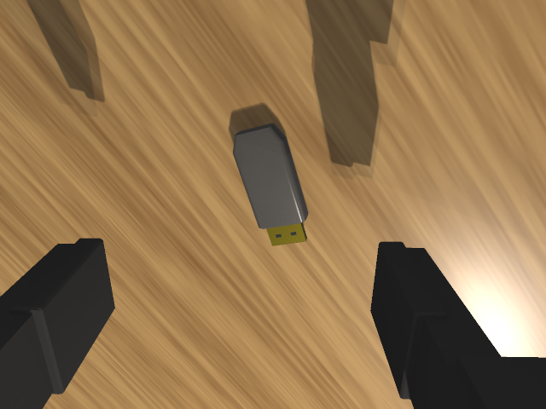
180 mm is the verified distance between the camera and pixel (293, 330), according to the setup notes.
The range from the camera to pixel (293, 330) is 180 mm.
